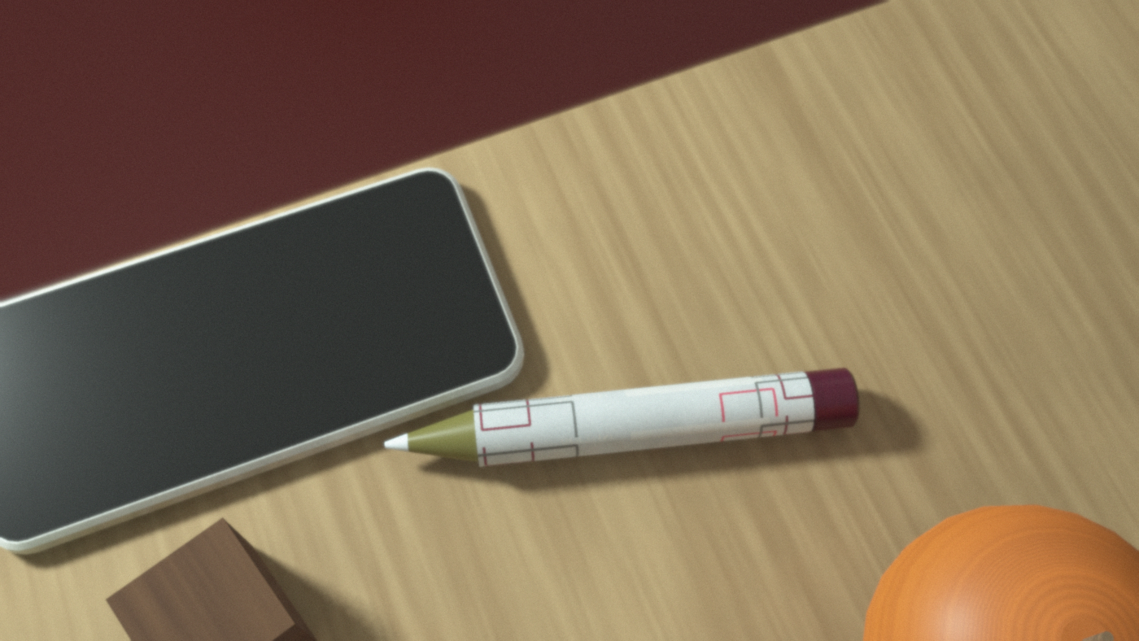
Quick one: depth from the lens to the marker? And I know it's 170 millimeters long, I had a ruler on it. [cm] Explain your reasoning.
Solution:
Real span = 17.0 cm (as stated)
Edge pixels: (385, 445), (858, 395)
Span in the image = √((858 - 385)² + (445 - 395)²) = 476 px
Focal length ≈ 1190 px
Distance = focal length · real span / span in the image = 1190 · 17.0 / 476 = 42.5 cm
